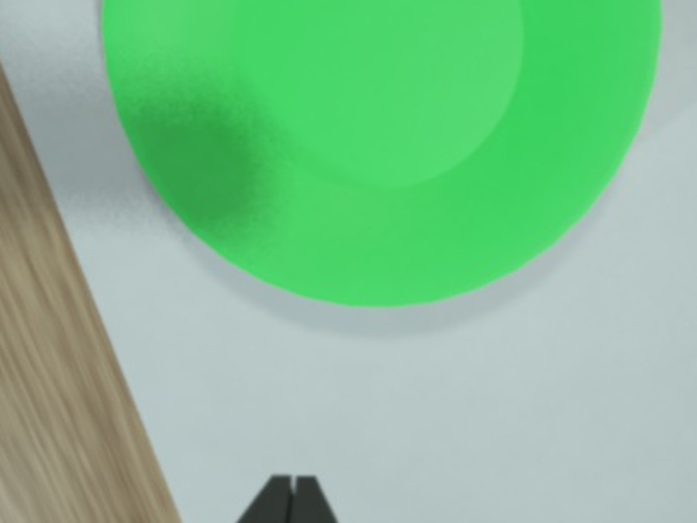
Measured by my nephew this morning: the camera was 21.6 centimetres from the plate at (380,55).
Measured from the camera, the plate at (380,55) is 21.6 centimetres away.
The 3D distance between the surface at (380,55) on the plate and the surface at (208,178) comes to 6.4 centimetres.
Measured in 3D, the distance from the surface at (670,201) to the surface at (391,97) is 9.2 centimetres.
